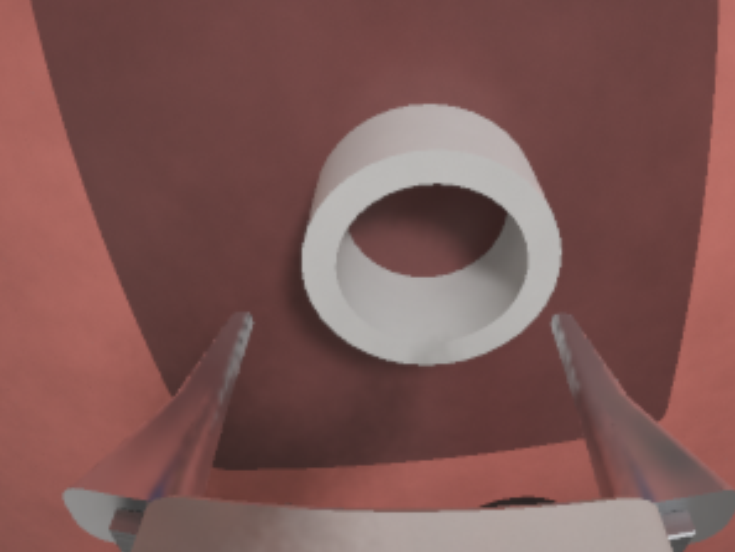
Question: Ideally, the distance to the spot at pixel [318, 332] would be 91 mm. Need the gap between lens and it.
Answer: 325 mm

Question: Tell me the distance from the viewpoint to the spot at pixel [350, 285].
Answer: 263 mm

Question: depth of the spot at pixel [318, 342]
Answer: 329 mm

